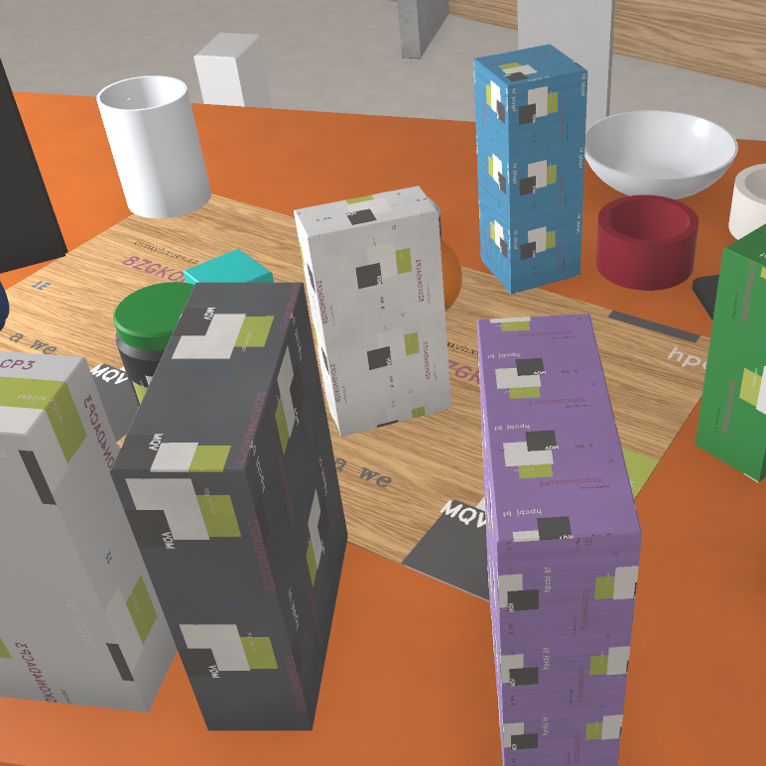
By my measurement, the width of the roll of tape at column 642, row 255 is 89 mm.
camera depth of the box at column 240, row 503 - 459 mm
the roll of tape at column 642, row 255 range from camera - 906 mm
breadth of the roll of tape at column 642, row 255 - 89 mm
